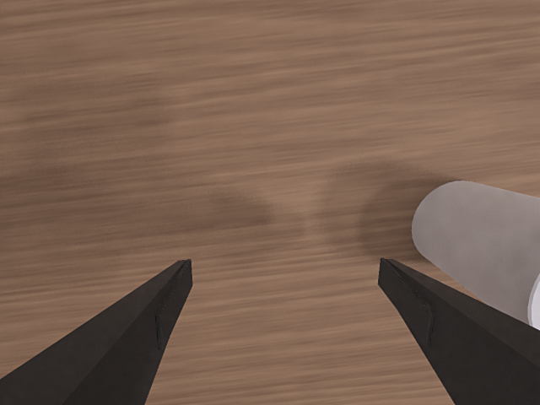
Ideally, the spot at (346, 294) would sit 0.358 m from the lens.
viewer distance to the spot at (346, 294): 0.191 m
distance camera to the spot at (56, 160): 0.163 m
